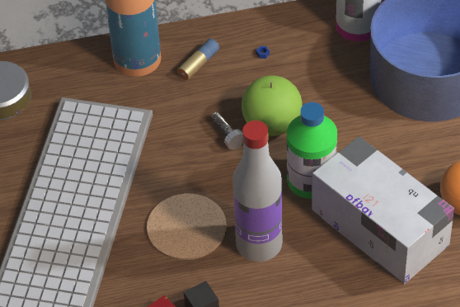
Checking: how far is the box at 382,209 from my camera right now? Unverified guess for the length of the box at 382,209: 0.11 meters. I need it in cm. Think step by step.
Actual span ≈ 18.6 cm
Endpoints: (325, 162), (439, 254)
Apparent span = √((439 - 325)² + (254 - 162)²) = 146 px
Focal length ≈ 1620 px
Distance from the camera = focal length · actual span / apparent span = 1620 · 18.6 / 146 = 206.4 cm
